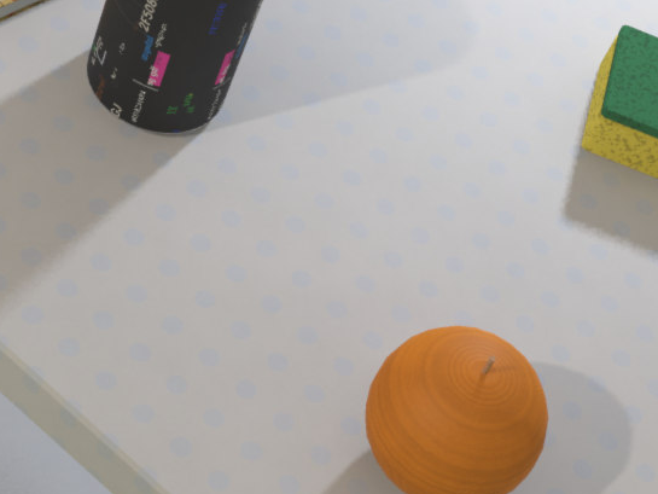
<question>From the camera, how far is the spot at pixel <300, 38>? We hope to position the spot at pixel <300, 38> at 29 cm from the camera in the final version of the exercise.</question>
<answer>Around 105.6 cm</answer>
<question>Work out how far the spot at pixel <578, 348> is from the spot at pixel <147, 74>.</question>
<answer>Around 23.3 cm</answer>
